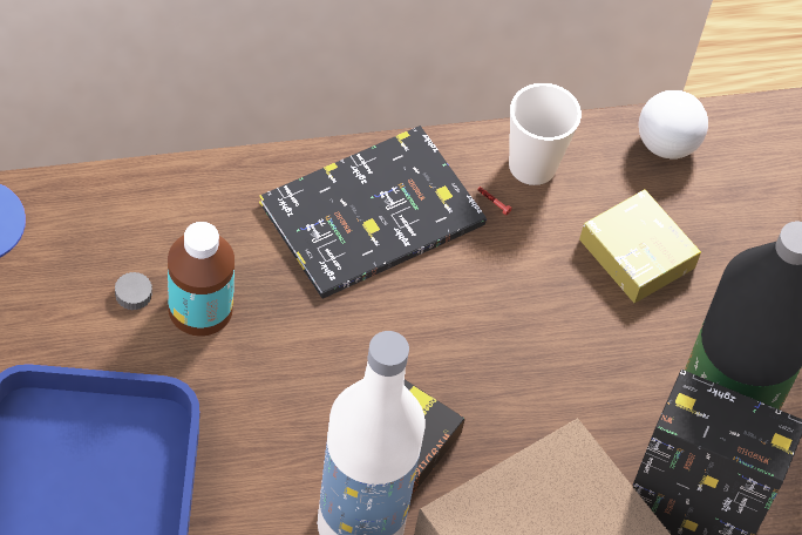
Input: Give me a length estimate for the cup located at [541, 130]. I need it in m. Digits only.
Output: 0.1
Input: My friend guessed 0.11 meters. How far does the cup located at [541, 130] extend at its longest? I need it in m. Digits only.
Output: 0.1
